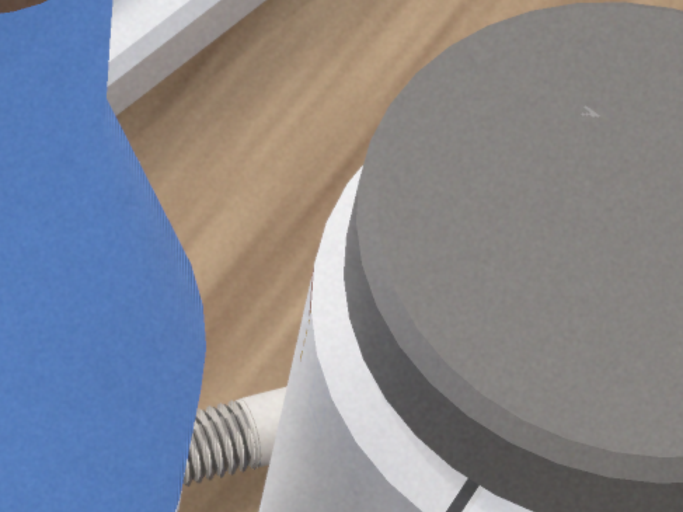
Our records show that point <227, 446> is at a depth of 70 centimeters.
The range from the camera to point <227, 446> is 70 centimeters.
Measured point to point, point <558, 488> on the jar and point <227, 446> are 15 centimeters apart.
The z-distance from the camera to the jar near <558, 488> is 55 centimeters.
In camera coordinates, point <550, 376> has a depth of 55 centimeters.
